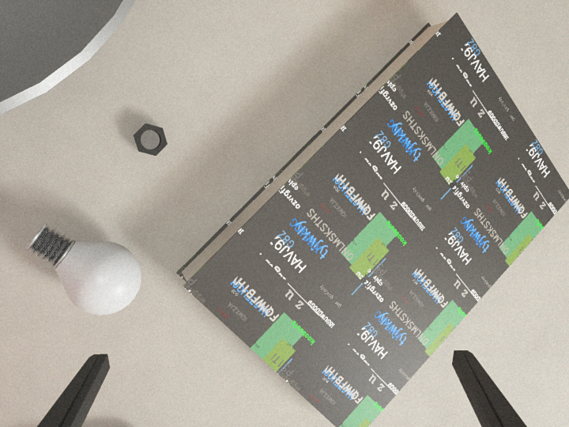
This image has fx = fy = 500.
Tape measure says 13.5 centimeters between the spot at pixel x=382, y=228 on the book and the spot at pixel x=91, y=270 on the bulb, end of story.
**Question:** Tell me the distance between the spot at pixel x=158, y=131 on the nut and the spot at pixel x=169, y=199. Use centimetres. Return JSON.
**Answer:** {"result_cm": 3.2}

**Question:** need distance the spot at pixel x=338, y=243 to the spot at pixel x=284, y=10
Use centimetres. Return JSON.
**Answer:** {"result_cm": 11.4}

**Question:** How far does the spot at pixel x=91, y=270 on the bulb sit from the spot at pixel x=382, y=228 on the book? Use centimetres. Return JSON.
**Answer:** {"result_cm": 13.5}

